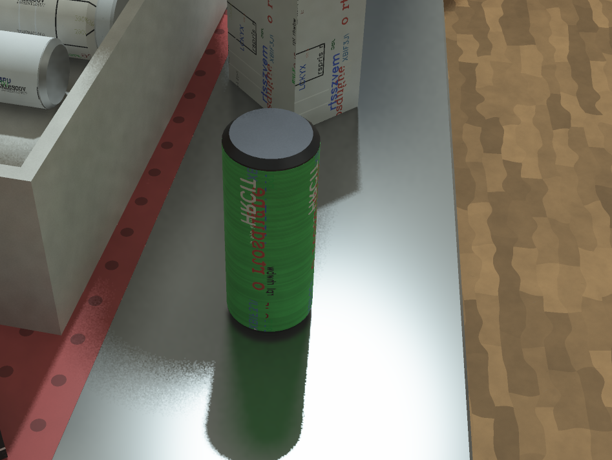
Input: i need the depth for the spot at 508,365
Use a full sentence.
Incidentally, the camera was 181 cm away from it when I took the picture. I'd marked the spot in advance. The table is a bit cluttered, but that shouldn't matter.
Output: The depth of the spot at 508,365 is 181 cm.
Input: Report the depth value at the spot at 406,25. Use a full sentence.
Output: The spot at 406,25 sits 96.8 cm from the camera.
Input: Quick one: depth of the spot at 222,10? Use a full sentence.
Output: The spot at 222,10 has a depth from the camera of 96.8 cm.
